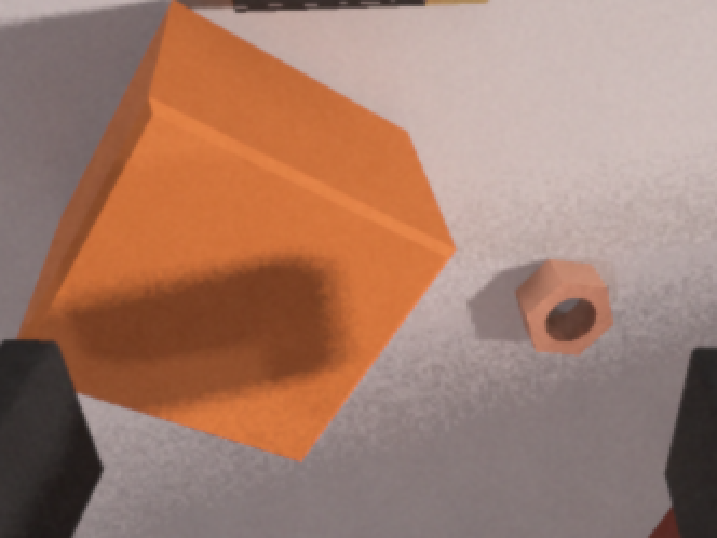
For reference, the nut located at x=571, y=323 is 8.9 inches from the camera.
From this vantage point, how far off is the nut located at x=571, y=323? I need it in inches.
8.9 inches
